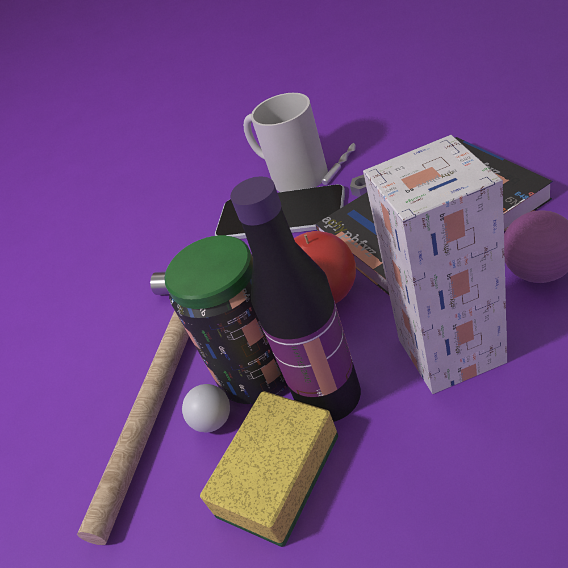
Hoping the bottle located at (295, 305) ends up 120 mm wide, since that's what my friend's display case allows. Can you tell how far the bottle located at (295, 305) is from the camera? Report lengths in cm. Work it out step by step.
True span ≈ 5.7 cm
Edges: (255, 312), (329, 287)
Span in the image = √((329 − 255)² + (312 − 287)²) = 78 px
Focal length ≈ 610 px
Distance = focal length × true span / span in the image = 610 × 5.7 / 78 = 44.6 cm
